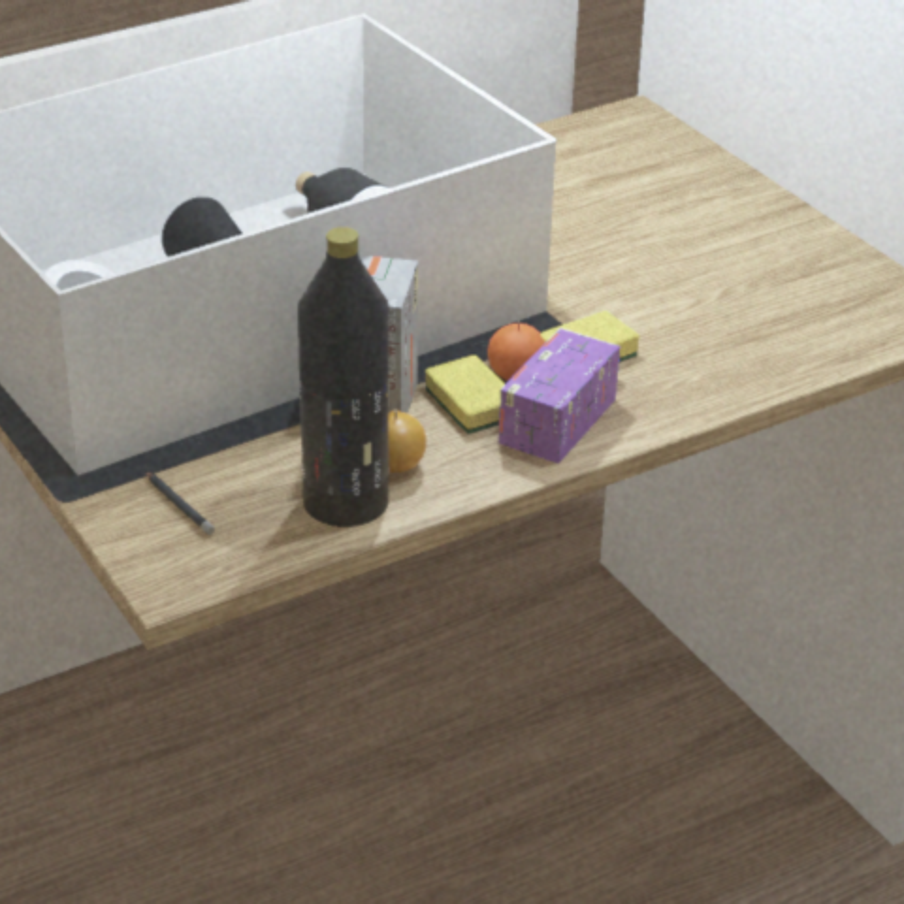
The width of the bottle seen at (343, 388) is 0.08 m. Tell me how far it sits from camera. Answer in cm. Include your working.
Physical size = 8.0 cm (given)
Opposite edges: (300, 377), (388, 377)
Apparent size = 388 - 300 = 88 px
Focal length ~ 2030 px
Distance from the camera = focal length * physical size / apparent size = 2030 * 8.0 / 88 = 184.5 cm
